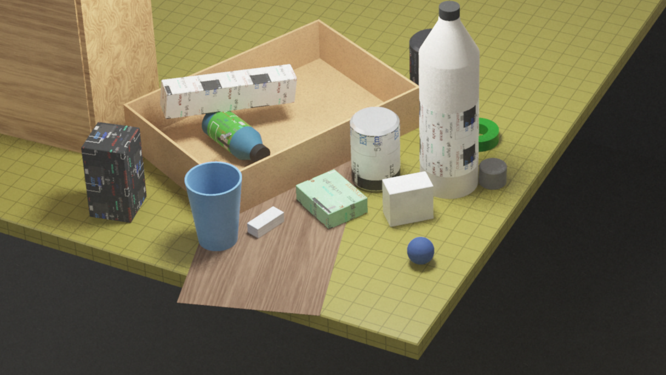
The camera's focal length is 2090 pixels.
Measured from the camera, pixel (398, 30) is 3.52 m away.
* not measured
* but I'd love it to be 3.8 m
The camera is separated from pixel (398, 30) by 3.52 m.
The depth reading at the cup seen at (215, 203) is 2.99 m.
